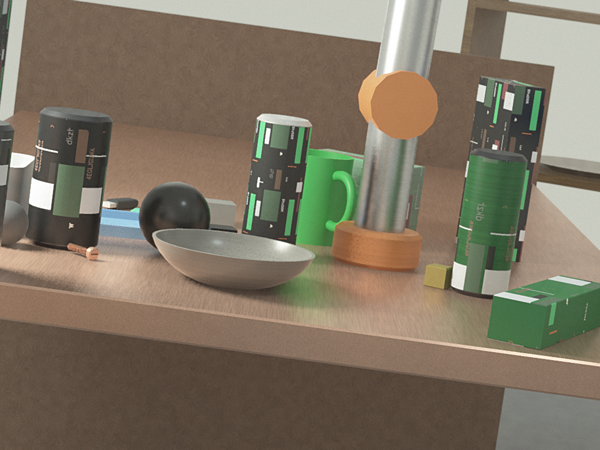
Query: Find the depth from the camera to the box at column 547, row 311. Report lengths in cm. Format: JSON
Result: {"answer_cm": 160}
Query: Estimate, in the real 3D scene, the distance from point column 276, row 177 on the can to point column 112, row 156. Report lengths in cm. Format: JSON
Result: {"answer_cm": 71}
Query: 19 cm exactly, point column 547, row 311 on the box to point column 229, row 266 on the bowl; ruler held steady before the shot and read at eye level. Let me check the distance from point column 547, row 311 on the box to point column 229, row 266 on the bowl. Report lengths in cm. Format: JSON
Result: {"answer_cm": 19}
